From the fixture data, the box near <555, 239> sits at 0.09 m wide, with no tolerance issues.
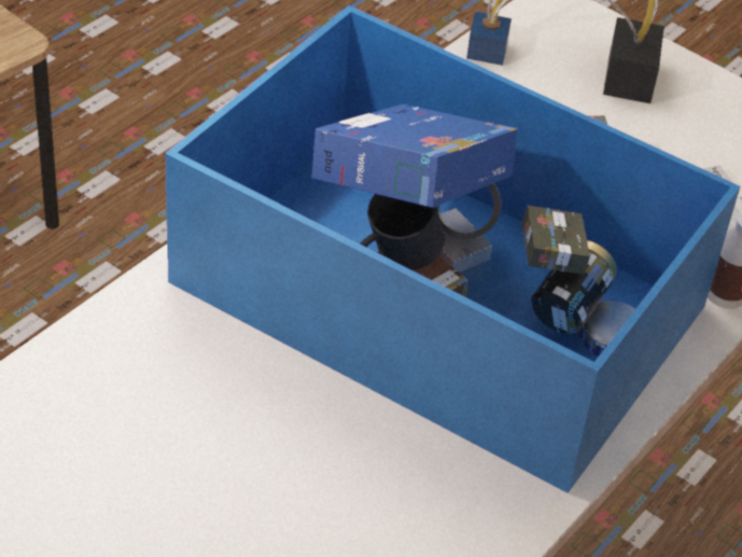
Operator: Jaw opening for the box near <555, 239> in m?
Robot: 0.09 m
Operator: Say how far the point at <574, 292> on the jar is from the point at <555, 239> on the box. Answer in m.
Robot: 0.08 m
